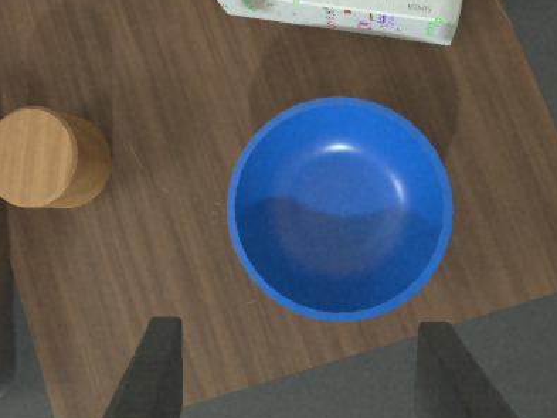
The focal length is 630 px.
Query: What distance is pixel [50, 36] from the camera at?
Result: Pixel [50, 36] sits about 270 millimeters away.
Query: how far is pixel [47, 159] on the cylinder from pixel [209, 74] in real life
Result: That's roughly 74 millimeters.
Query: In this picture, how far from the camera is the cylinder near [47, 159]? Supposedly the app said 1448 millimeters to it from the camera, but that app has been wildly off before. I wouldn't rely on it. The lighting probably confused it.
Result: Around 235 millimeters.
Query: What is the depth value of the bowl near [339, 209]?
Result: I'd say 245 millimeters.
